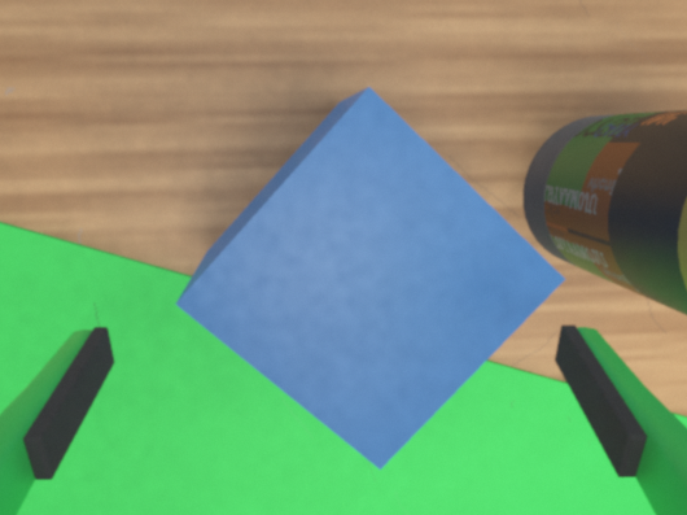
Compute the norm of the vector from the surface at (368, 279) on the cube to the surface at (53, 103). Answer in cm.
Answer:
10.2 centimetres.
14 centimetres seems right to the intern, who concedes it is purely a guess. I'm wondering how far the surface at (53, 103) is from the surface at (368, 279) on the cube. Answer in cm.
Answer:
10.2 centimetres.
